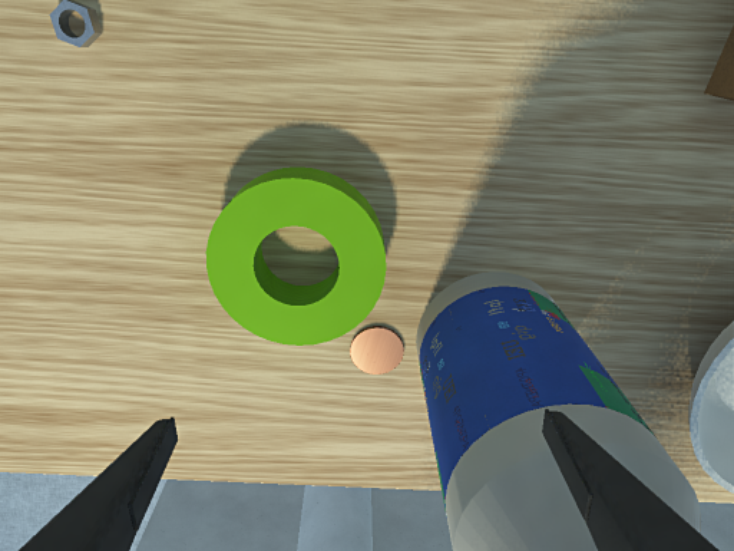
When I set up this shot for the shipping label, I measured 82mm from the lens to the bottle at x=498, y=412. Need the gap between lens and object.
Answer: 82mm.
